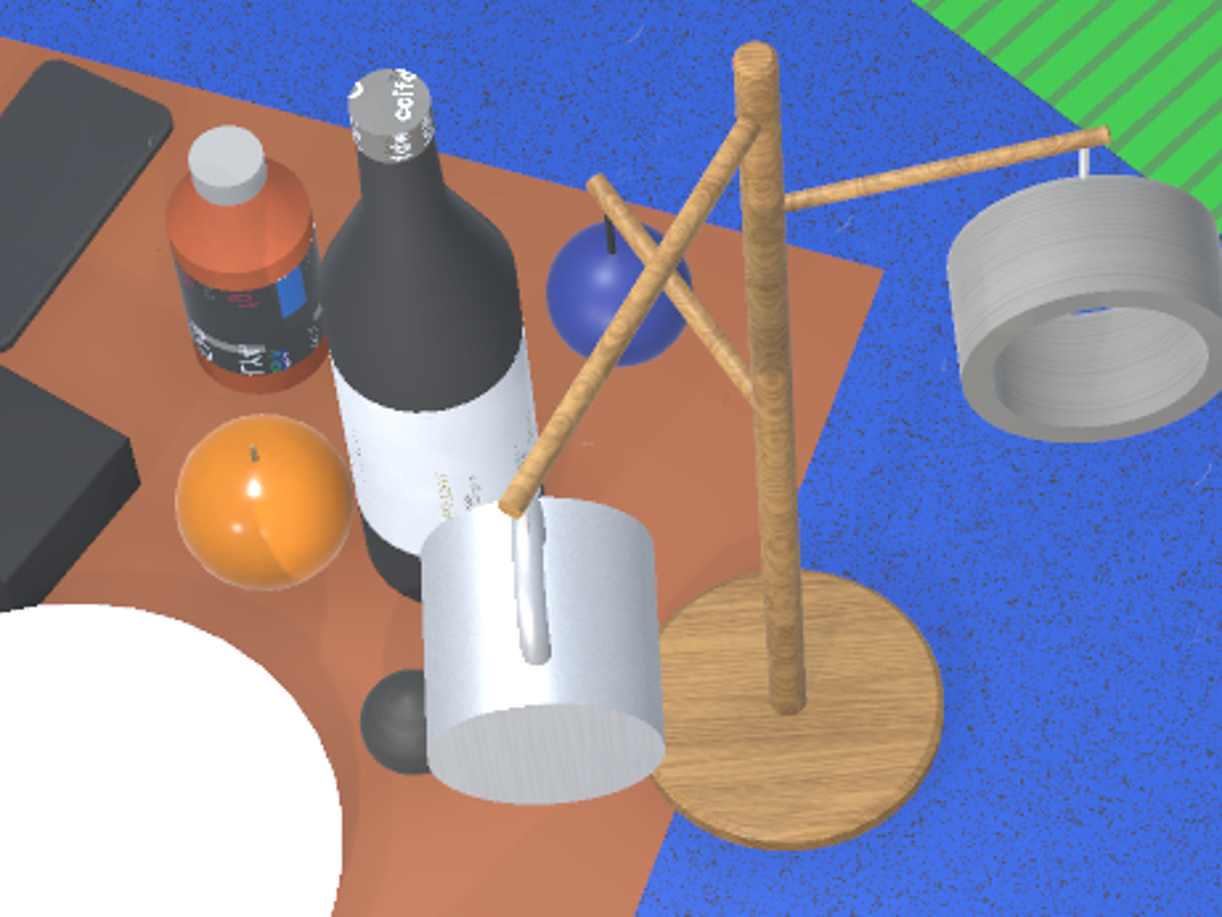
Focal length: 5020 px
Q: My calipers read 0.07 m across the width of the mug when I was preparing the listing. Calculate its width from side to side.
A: 0.07 m
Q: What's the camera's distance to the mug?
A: 1.48 m
